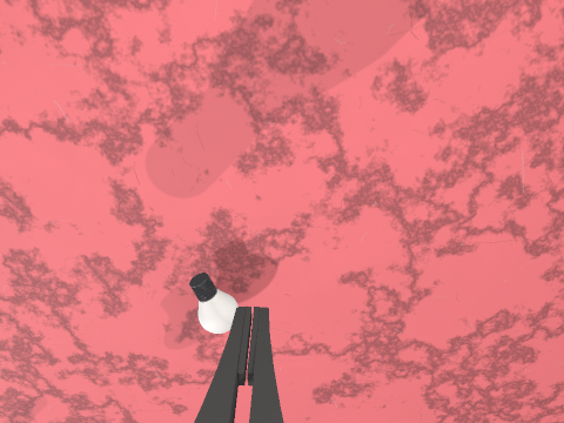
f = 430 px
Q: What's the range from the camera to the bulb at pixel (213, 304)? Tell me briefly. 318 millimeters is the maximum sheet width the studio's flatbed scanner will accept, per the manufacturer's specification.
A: Somewhere near 244 millimeters.
